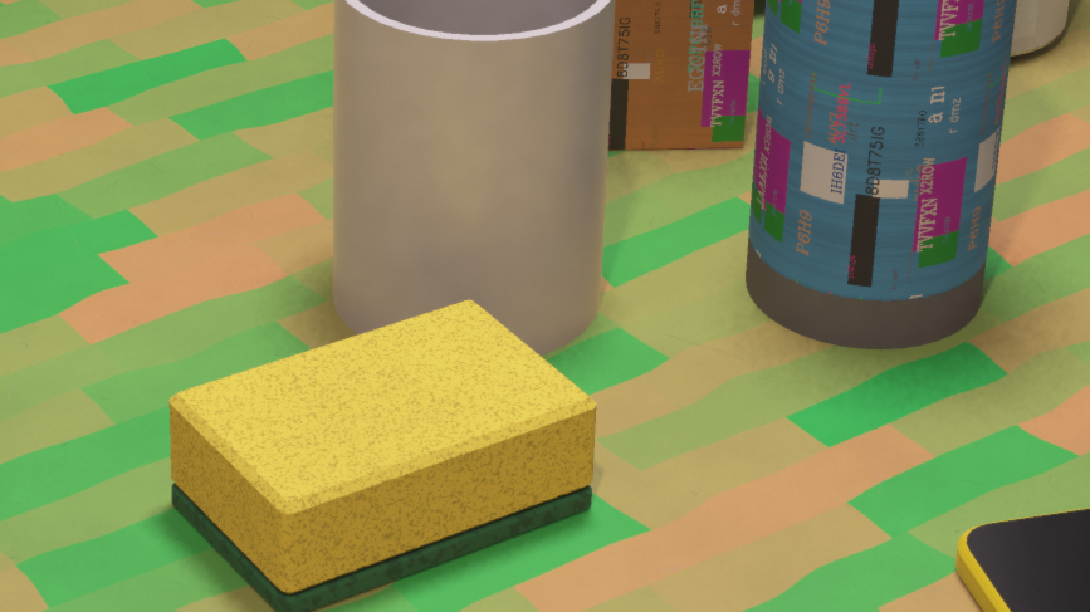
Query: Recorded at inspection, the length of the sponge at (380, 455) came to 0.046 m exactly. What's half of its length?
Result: 0.023 m
